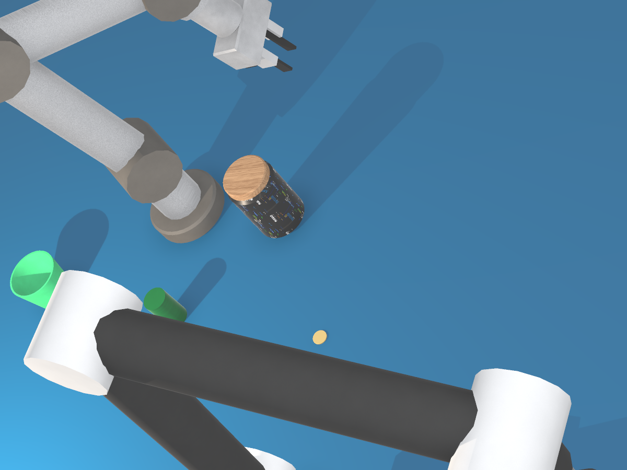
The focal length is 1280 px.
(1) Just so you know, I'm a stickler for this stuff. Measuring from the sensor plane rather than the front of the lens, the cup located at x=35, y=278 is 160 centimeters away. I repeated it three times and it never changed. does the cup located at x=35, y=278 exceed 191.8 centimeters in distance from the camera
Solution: no
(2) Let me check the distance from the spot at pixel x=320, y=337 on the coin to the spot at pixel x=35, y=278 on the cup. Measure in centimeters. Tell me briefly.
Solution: I get 41.4 centimeters.
